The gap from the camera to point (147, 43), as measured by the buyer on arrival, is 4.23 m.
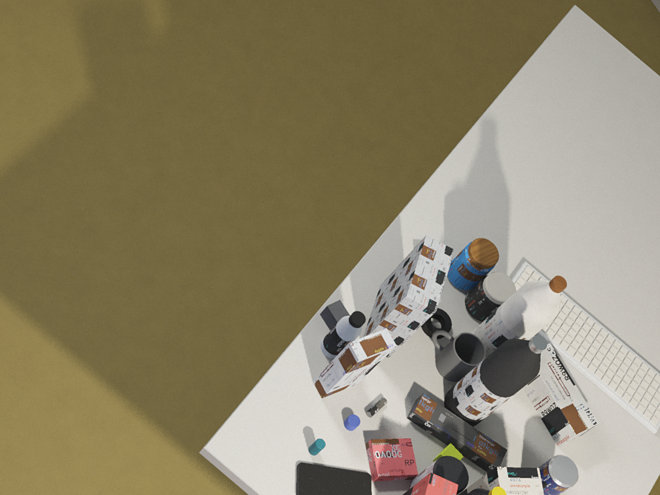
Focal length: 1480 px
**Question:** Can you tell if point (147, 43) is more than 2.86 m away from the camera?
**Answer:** yes

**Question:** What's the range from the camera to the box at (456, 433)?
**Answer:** 2.88 m

